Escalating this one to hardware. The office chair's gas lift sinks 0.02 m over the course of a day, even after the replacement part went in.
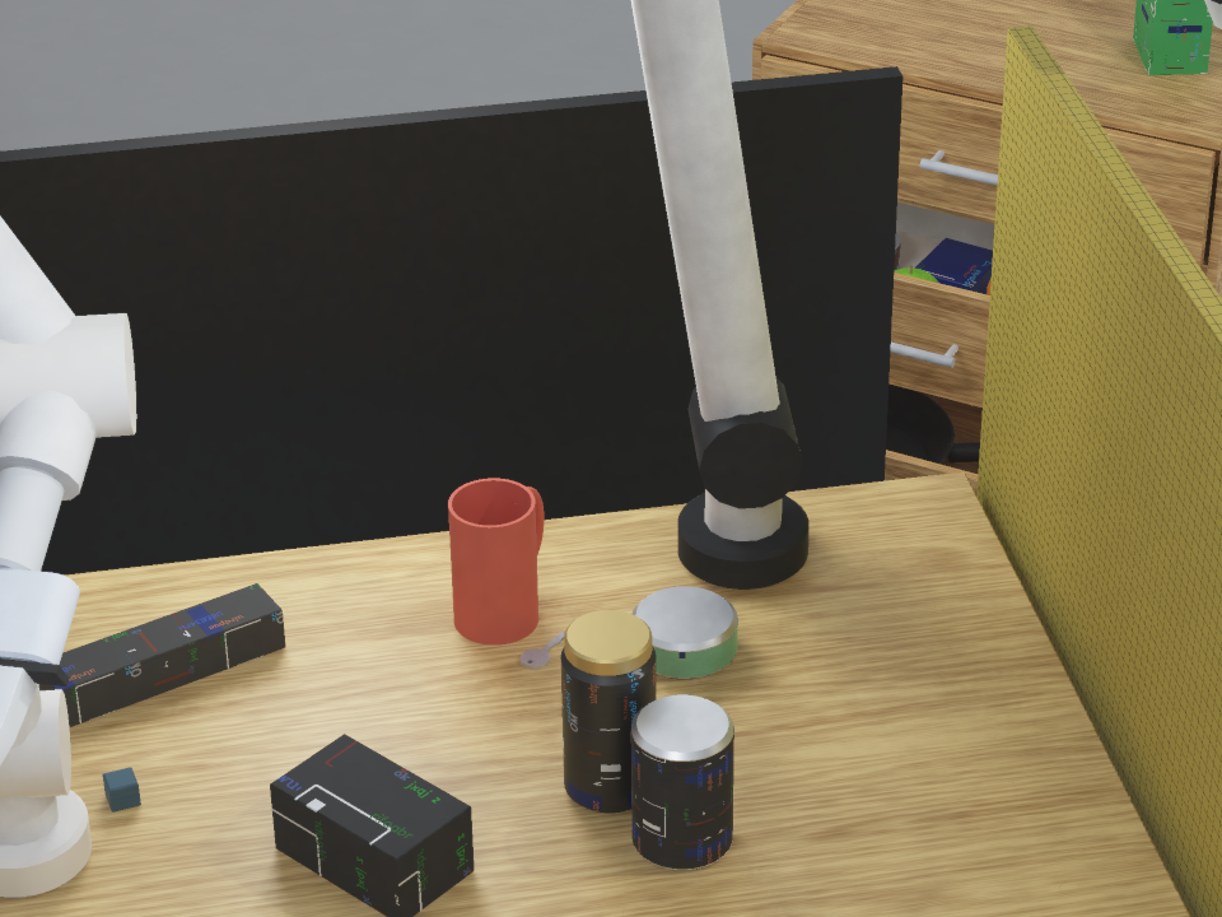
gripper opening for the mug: 0.07 m
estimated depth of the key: 2.42 m
